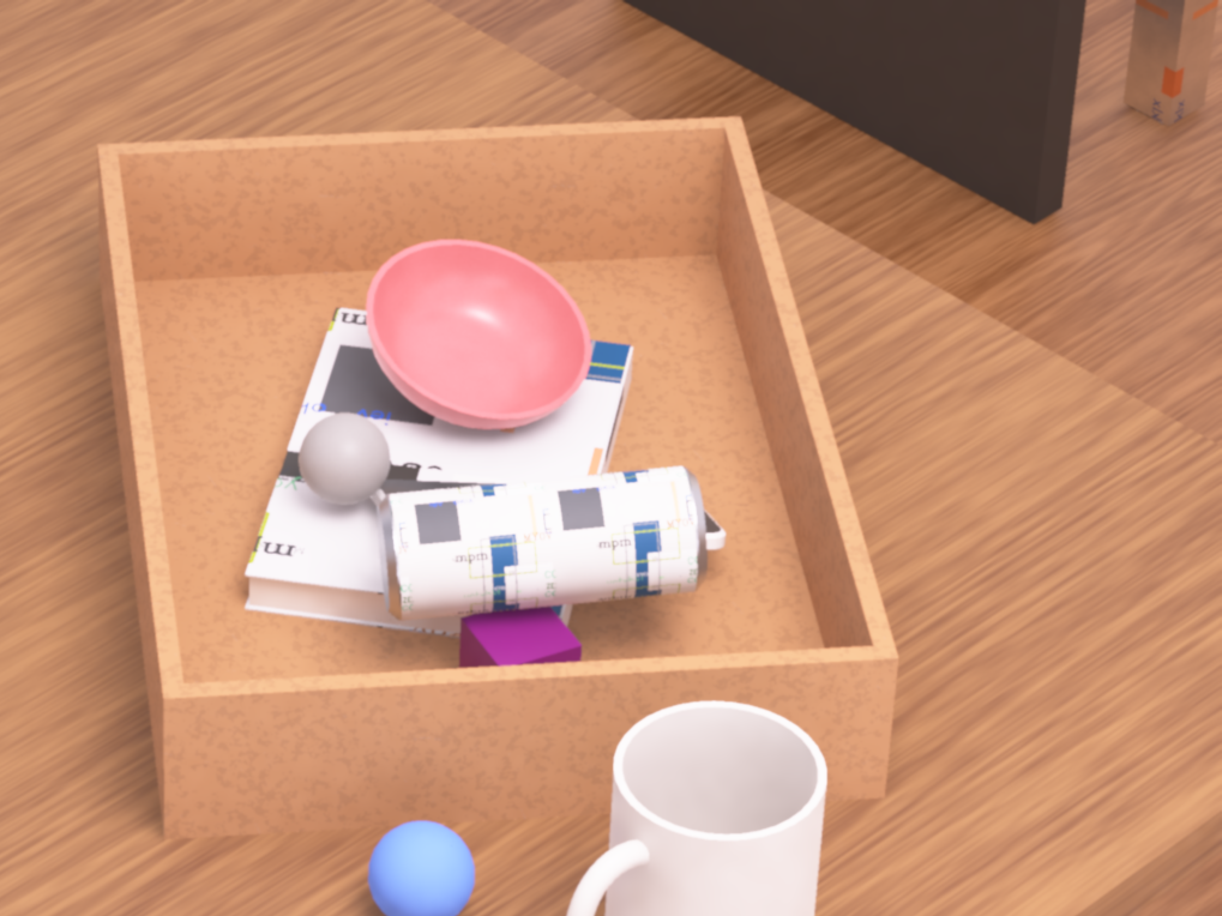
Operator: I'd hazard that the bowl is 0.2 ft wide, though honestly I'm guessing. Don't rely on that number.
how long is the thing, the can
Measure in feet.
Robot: It measures roughly 0.4 ft.
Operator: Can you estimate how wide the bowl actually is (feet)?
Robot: I'd estimate 0.3 ft.
